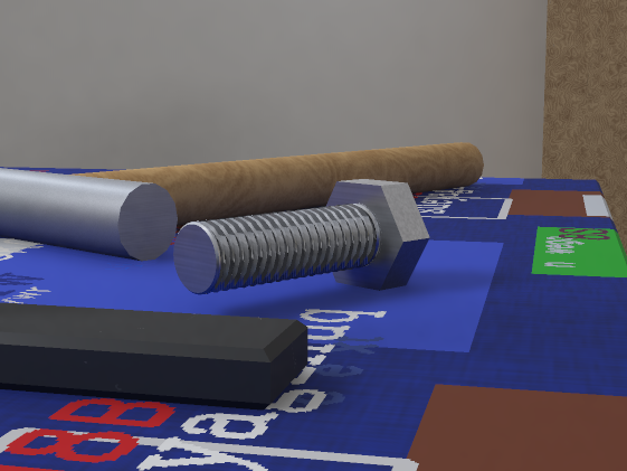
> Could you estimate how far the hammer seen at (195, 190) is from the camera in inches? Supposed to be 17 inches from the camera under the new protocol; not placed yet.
18
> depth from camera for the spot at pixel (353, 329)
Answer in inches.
11
